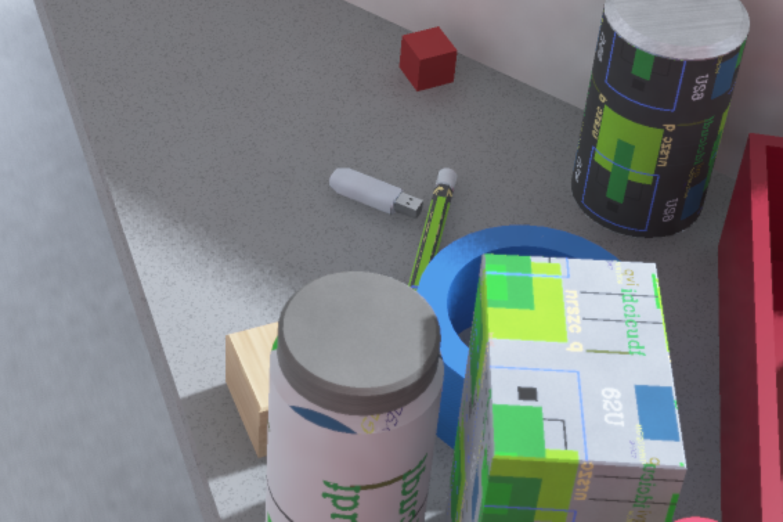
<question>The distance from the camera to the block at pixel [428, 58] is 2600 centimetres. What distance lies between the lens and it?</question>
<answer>Roughly 89.8 centimetres. The 2600 centimetres figure must have the wrong number or unit.</answer>
